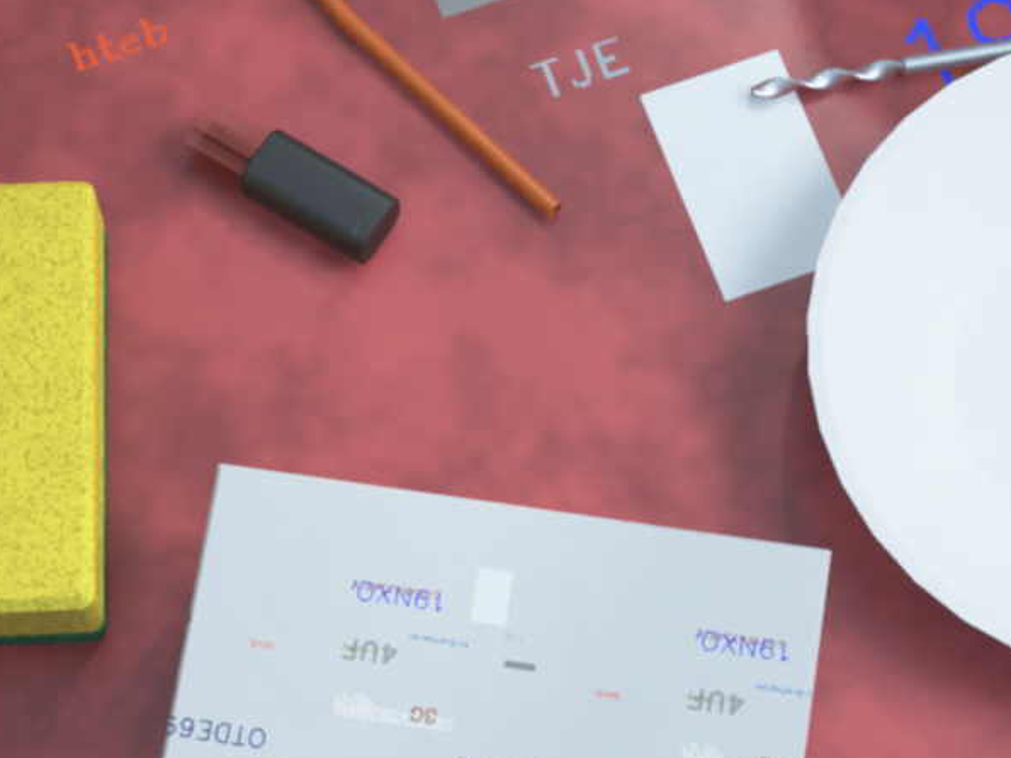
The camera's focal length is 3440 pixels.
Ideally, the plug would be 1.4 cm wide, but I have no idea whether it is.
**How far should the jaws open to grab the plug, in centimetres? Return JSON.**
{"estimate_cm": 1.6}

